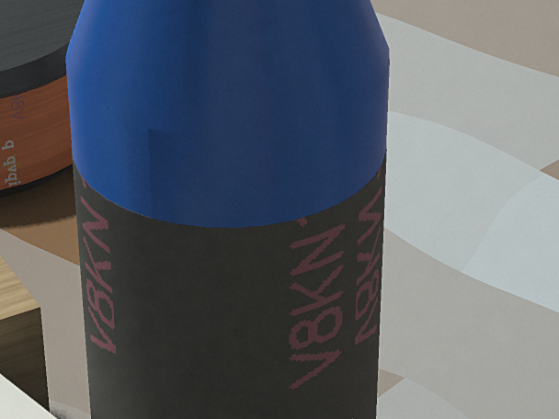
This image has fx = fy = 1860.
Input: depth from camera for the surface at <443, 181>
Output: 18.4 in
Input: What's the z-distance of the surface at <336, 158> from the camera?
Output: 10.9 in
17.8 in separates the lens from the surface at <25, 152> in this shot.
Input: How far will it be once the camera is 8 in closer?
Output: 9.8 in
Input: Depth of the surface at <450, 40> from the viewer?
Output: 20.9 in
